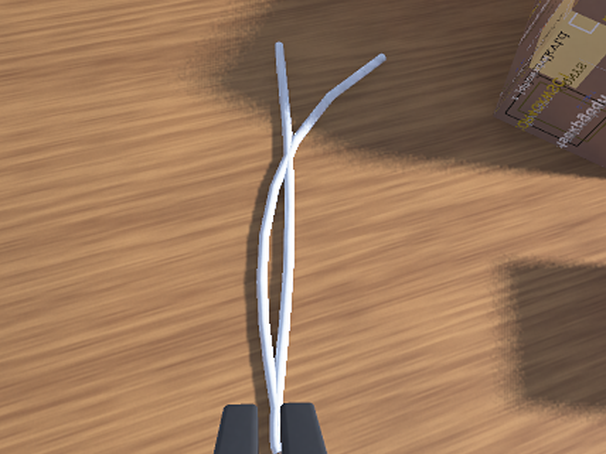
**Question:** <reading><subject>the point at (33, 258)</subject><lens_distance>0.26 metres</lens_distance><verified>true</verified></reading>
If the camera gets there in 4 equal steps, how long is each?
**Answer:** That comes to 0.065 metres.

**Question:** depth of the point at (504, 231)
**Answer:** 0.312 metres from the camera.

